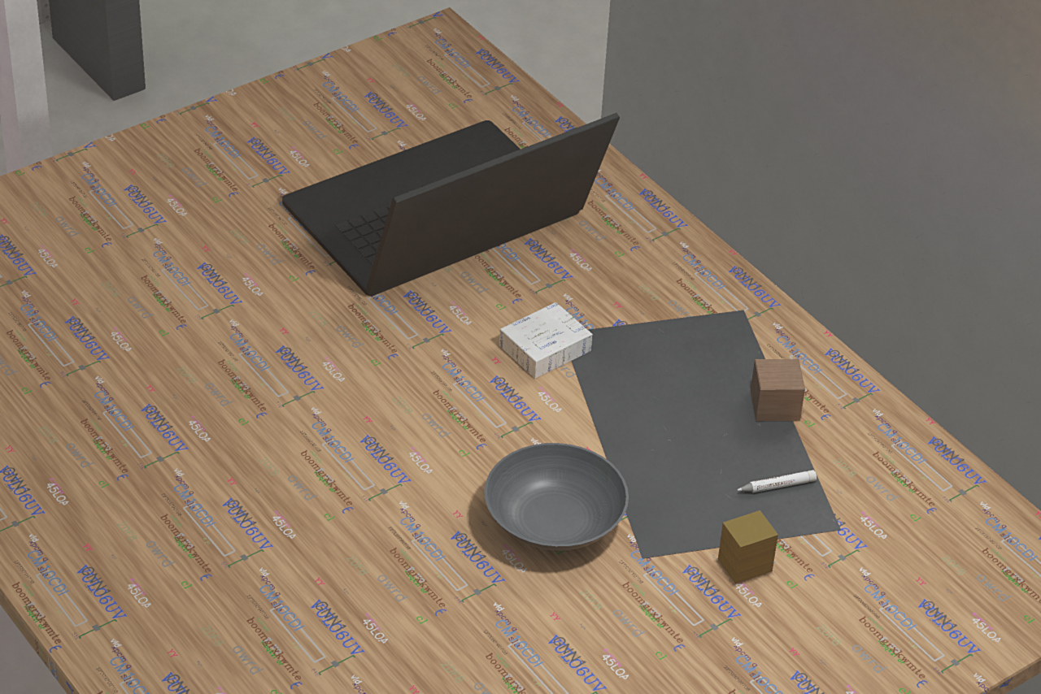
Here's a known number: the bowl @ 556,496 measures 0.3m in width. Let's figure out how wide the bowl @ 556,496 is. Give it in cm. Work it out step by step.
Actual size ≈ 30.0 cm, as given
No estimate is needed, so the answer is 30.0 cm.
